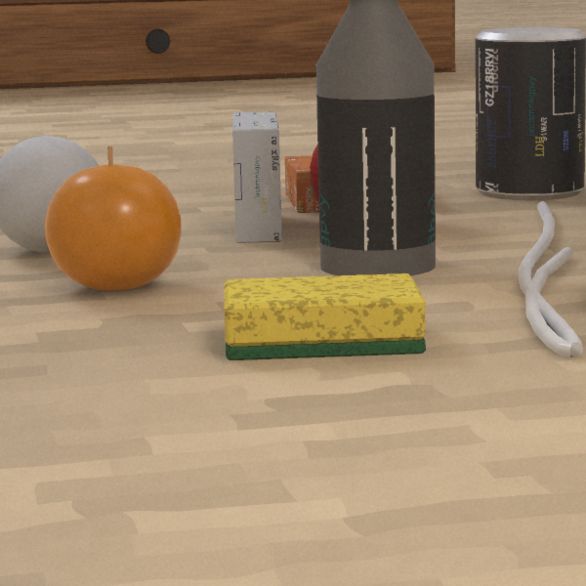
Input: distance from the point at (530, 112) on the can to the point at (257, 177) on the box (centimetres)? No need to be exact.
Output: 22 cm.
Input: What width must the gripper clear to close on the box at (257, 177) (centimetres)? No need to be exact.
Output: 3 cm.
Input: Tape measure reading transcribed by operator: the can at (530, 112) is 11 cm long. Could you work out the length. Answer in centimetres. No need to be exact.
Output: 11 cm.
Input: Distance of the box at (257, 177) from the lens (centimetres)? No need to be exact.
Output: 101 cm.
